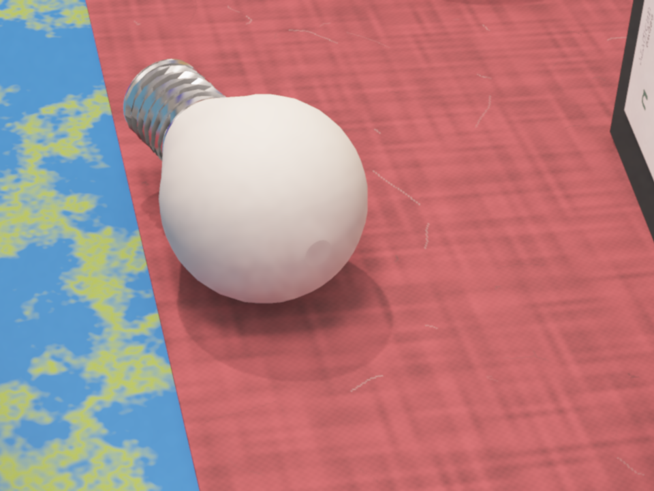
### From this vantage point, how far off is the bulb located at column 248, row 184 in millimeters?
432 millimeters

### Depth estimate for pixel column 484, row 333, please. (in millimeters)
463 millimeters

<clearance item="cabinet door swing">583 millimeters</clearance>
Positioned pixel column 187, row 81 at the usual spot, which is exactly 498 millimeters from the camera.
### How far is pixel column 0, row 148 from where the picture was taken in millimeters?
541 millimeters

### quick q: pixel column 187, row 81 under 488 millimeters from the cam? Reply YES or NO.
NO

